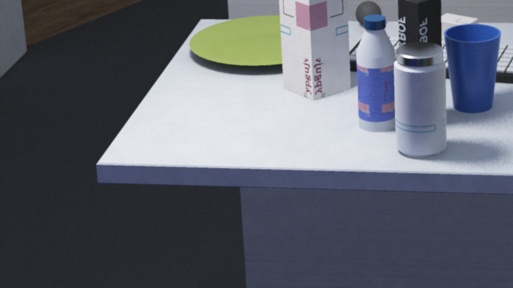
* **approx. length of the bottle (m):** 0.16
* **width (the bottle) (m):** 0.05
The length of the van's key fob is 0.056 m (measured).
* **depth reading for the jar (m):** 1.92
